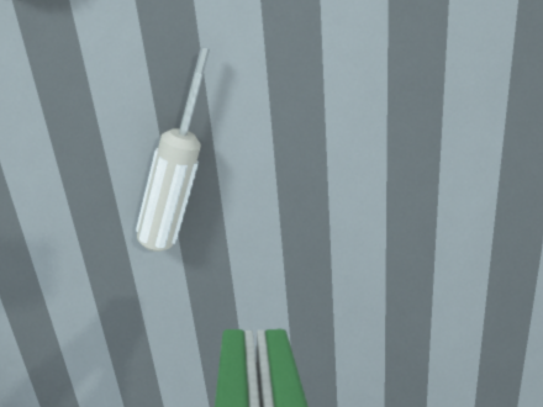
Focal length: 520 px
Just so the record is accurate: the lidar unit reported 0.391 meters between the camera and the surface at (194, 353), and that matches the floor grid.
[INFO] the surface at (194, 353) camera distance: 0.391 meters
